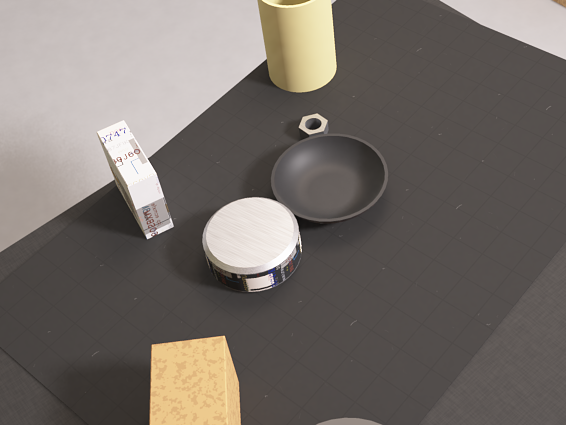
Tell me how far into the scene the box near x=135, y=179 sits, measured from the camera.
roughly 77.5 cm
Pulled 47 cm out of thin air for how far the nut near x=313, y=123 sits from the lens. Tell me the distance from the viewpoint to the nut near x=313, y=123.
roughly 89.4 cm
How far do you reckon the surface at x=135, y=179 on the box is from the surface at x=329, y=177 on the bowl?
roughly 18.7 cm
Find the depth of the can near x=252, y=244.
roughly 76.8 cm
